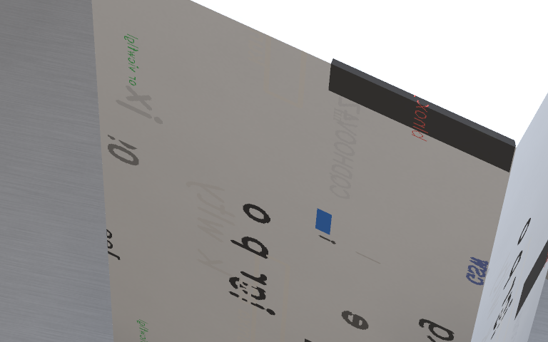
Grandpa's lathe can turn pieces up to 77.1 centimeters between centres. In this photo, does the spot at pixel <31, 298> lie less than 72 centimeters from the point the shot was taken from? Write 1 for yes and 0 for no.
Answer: 1
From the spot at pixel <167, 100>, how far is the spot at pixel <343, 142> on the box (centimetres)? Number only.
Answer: 4.3
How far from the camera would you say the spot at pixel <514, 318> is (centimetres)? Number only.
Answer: 51.7
